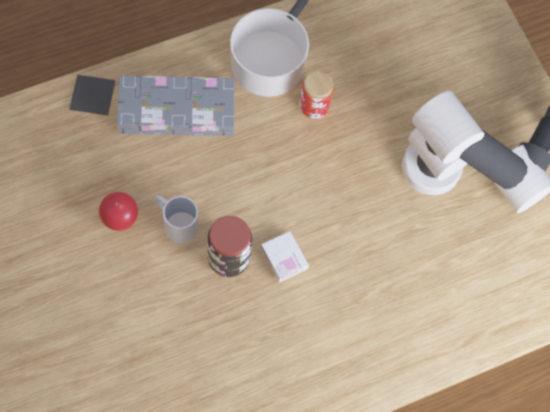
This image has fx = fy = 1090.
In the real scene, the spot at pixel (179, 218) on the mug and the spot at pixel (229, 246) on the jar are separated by 21 cm, point to point.
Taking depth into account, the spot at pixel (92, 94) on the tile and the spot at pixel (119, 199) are 29 cm apart.
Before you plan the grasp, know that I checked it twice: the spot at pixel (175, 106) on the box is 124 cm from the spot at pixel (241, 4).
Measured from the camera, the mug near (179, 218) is 230 cm away.
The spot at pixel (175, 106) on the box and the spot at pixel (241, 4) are 124 cm apart.
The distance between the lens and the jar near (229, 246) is 213 cm.
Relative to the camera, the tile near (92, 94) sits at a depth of 239 cm.
